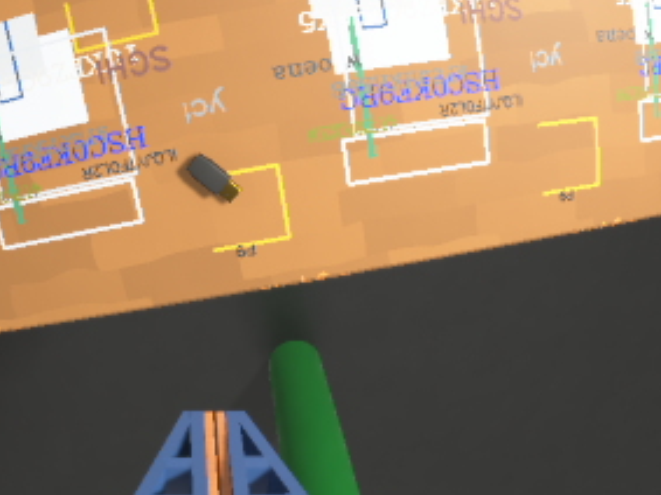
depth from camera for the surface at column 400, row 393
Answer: 1074 mm
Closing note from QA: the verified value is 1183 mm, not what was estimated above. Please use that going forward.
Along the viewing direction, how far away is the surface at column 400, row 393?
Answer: 1183 mm
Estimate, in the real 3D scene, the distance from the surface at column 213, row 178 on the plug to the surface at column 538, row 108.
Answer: 173 mm
